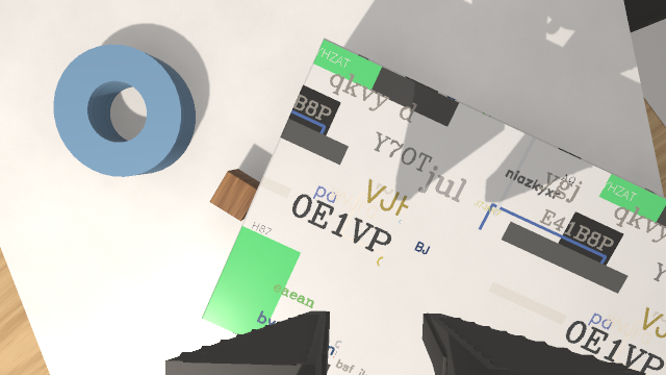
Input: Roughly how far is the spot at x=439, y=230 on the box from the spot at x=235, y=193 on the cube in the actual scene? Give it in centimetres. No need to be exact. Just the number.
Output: 11
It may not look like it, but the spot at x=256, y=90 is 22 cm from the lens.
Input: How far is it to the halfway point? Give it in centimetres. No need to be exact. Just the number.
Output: 11
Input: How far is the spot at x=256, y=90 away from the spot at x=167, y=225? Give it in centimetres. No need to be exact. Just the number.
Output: 10
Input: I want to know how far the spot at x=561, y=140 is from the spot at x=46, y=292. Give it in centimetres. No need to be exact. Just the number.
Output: 33
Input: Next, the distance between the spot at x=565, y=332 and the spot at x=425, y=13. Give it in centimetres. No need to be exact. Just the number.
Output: 18
